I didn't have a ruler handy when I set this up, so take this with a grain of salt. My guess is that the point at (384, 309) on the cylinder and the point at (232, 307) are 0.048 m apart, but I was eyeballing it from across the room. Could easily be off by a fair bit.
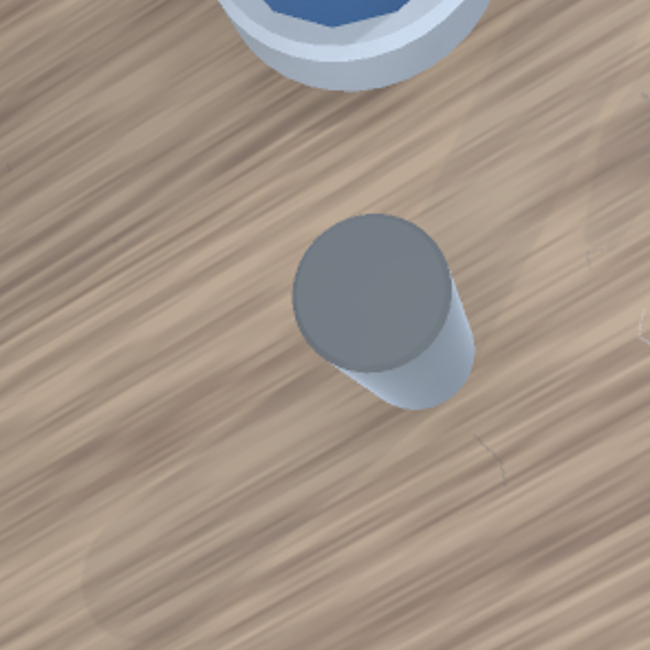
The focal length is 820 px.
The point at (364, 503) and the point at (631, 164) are 0.125 m apart.
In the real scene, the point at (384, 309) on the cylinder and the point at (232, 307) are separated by 0.095 m, point to point.
